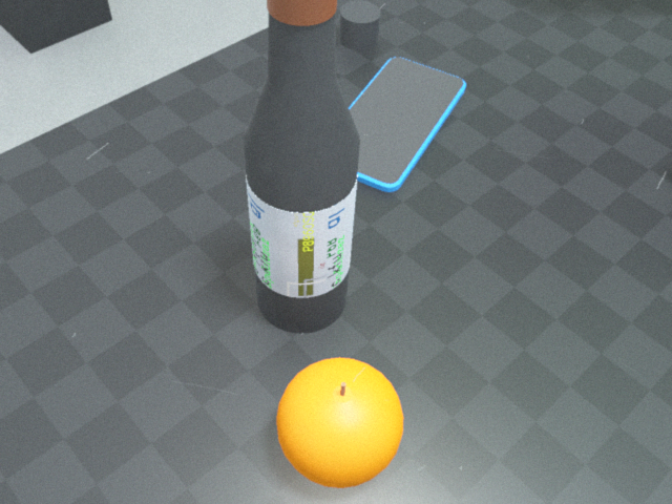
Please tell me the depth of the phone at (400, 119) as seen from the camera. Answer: 22.4 in
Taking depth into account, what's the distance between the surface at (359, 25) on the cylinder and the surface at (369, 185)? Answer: 7 in
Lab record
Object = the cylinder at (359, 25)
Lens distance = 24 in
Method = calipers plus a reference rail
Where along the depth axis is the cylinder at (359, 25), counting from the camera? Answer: 24 in
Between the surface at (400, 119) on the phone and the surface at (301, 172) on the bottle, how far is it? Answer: 9.8 in
